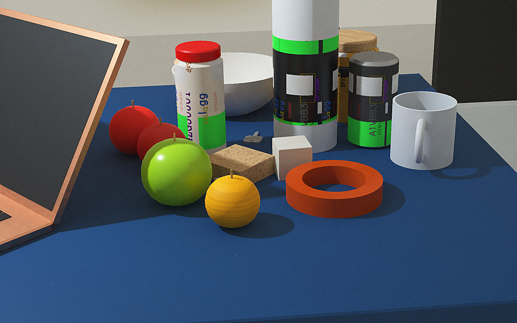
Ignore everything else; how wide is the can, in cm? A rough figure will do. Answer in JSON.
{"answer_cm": 6}
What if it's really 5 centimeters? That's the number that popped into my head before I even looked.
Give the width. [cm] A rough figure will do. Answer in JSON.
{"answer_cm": 6}
